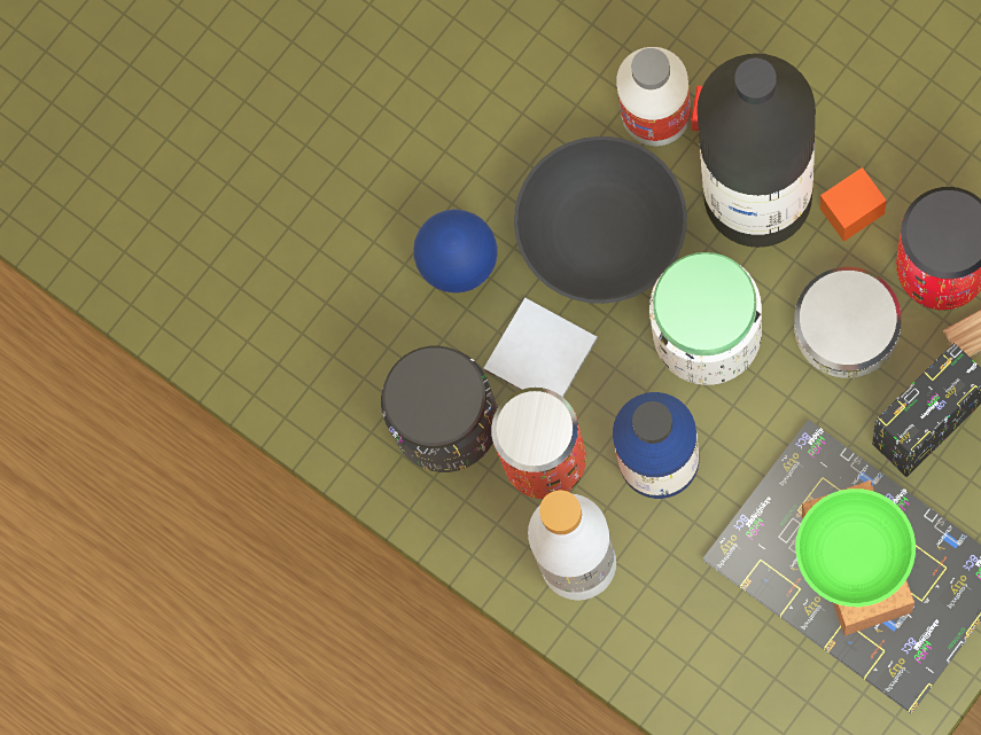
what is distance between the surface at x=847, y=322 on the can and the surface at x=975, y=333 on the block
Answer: 0.1 meters
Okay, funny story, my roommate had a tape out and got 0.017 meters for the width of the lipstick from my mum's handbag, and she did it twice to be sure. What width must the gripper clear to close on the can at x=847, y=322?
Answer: 0.08 meters
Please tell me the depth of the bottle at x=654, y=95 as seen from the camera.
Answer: 2.65 meters
